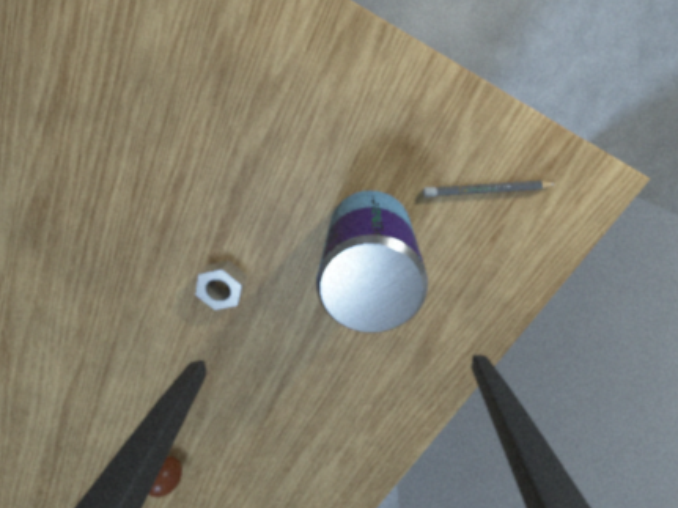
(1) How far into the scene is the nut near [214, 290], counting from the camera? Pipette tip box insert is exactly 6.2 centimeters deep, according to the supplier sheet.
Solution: roughly 37.5 centimeters
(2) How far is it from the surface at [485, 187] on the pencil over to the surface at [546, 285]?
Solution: roughly 12.6 centimeters
